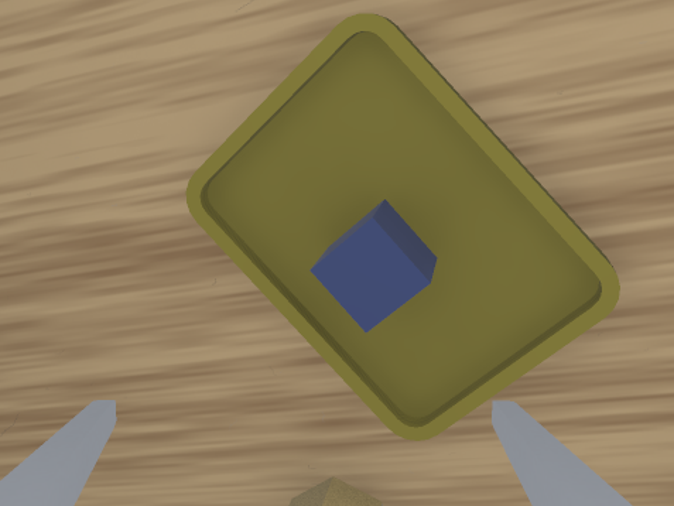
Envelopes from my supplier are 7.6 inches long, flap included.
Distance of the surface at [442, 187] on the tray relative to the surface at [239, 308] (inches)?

Approx. 3.7 inches.

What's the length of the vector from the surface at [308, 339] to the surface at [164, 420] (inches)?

Approx. 3.3 inches.

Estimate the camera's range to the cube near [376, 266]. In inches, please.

Approx. 9 inches.

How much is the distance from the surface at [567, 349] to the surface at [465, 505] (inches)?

Approx. 3 inches.

